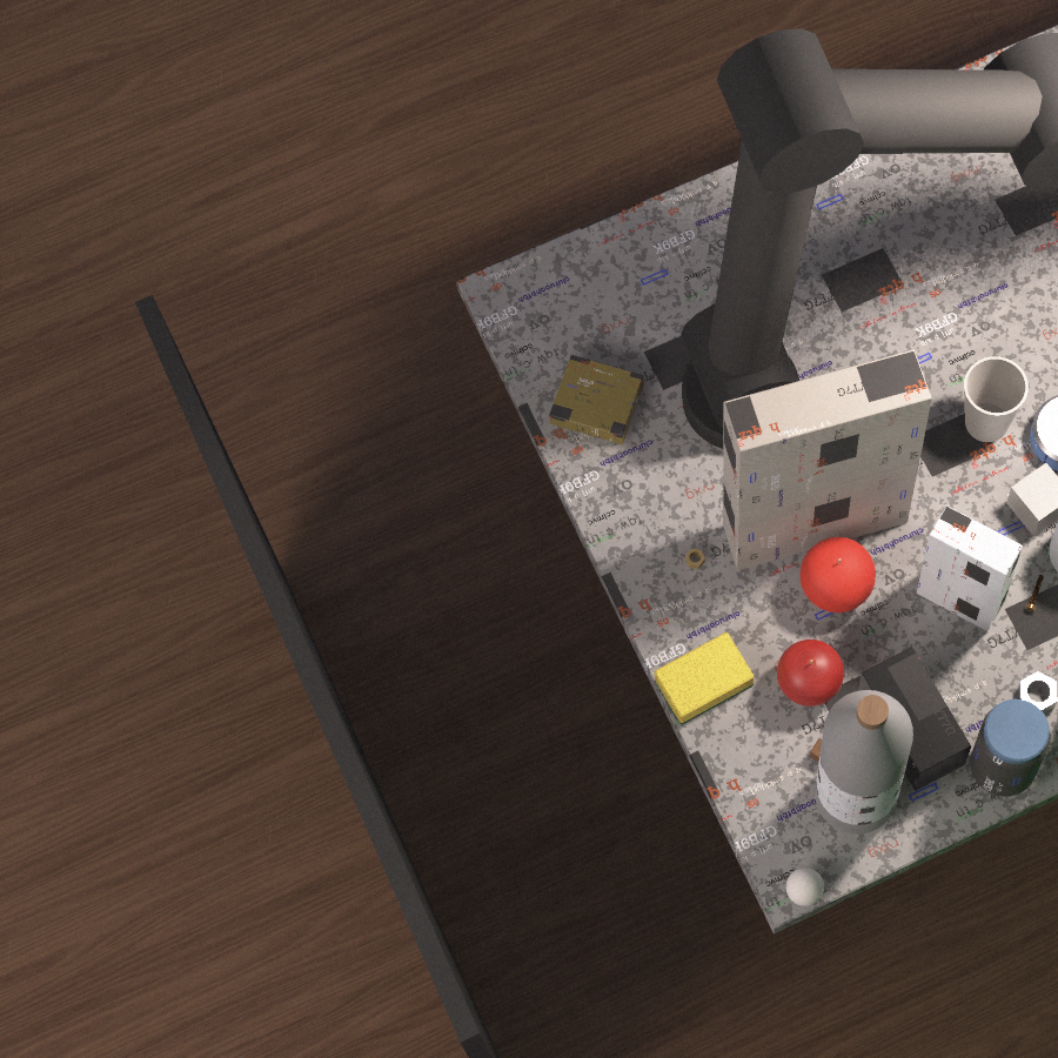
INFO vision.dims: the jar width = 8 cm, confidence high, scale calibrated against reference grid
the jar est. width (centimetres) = 8
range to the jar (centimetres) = 301
